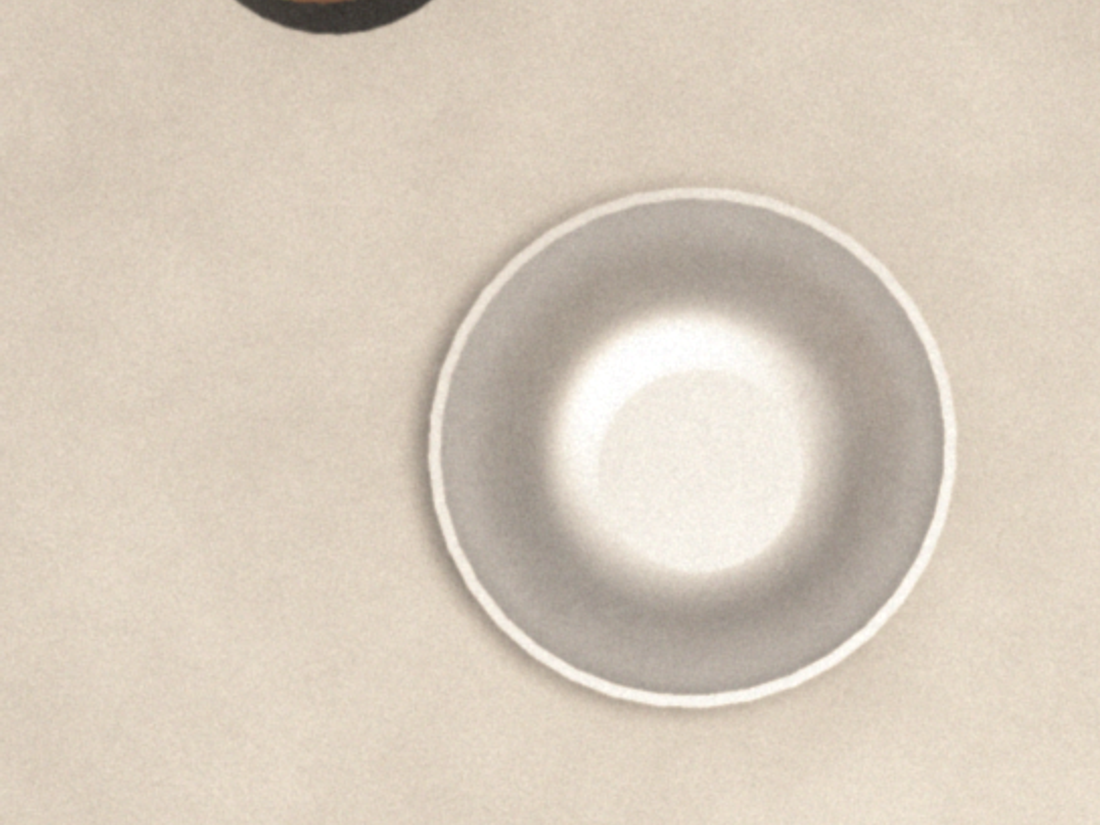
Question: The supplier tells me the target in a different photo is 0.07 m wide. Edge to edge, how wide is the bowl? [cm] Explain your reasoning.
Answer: Depth: about 225.5 cm
Edges: (429, 447), (955, 447)
Size in pixels = 955 - 429 = 526 px
Focal length: about 8180 px
Physical size = depth * size in pixels / focal length = 225.5 * 526 / 8180 = 14.5 cm
